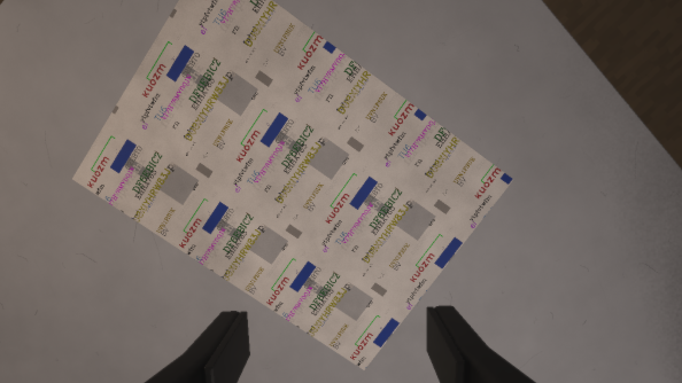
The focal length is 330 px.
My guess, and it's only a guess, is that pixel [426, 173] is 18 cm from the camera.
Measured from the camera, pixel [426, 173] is 27.3 cm away.
